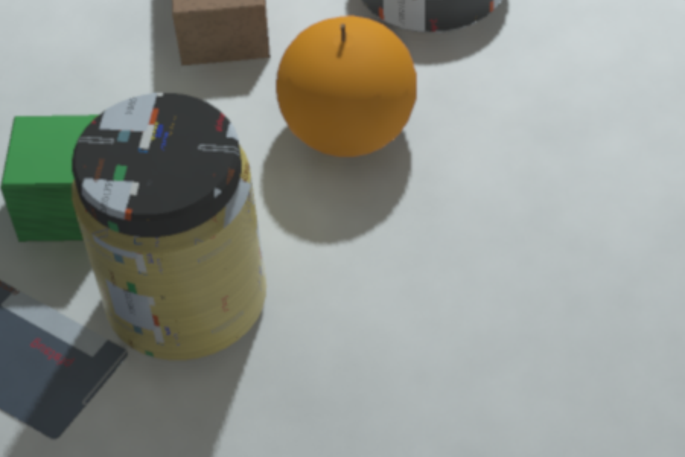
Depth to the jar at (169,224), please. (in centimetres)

61.7

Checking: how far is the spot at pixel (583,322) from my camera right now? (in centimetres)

70

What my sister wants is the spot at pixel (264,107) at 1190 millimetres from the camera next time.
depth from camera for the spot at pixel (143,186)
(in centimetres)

62.2

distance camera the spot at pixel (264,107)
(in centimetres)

79

